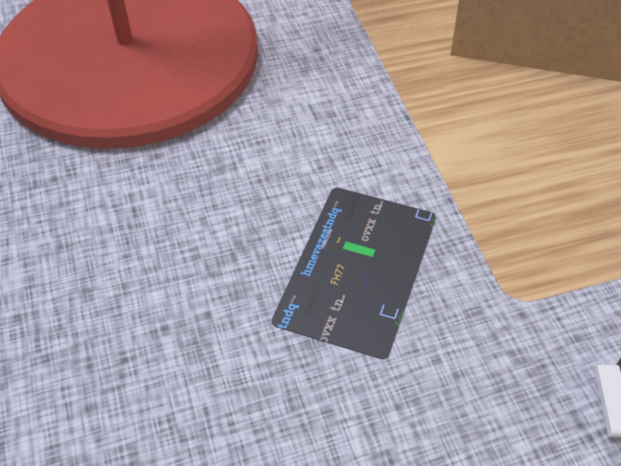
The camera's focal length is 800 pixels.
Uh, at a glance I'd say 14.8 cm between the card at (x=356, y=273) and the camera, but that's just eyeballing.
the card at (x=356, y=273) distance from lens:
36.6 cm
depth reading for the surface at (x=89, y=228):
38.5 cm
